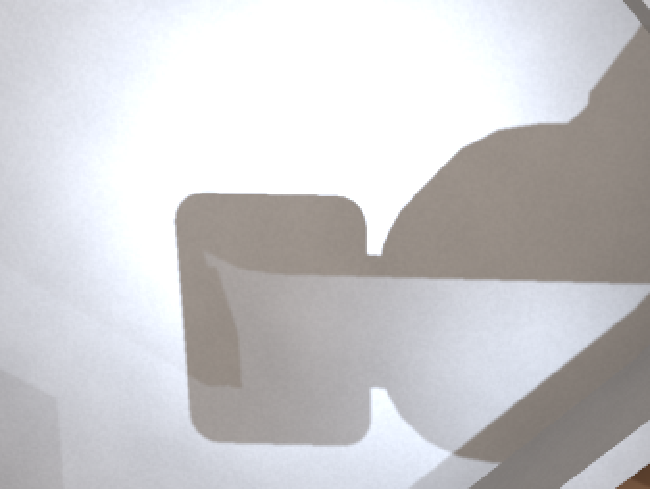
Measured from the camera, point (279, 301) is 184 mm away.
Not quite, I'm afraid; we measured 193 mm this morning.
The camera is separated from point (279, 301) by 193 mm.
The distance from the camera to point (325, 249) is 189 mm.
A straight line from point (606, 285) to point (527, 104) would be 38 mm long.
